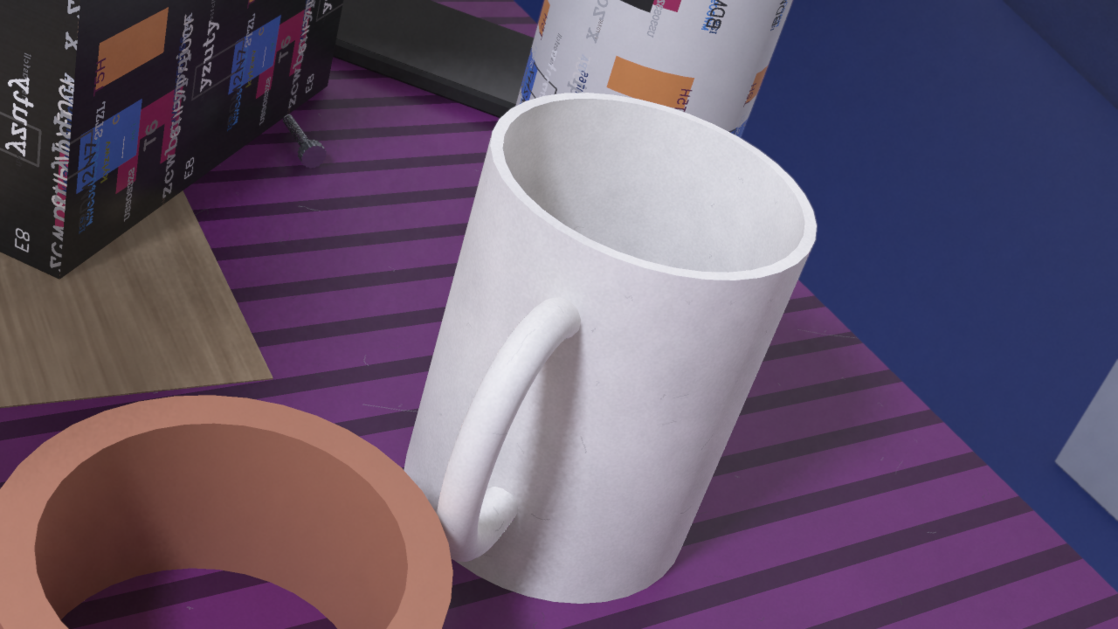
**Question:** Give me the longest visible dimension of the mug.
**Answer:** 13.4 cm.

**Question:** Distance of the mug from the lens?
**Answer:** 32.6 cm.

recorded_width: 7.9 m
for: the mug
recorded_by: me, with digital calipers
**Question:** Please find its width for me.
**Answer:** That 7.9 m doesn't fit this picture. I'd estimate 7.9 cm.

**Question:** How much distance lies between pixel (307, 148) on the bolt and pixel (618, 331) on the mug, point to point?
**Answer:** 22.1 cm.

